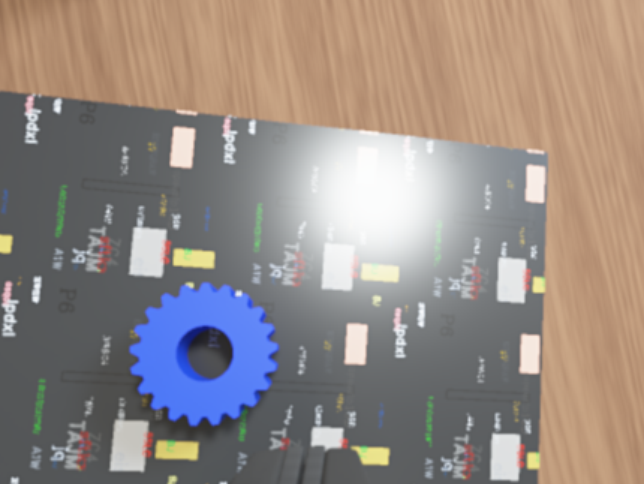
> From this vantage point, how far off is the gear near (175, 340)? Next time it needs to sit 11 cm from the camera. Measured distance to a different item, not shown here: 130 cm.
I'd estimate 17.3 cm.
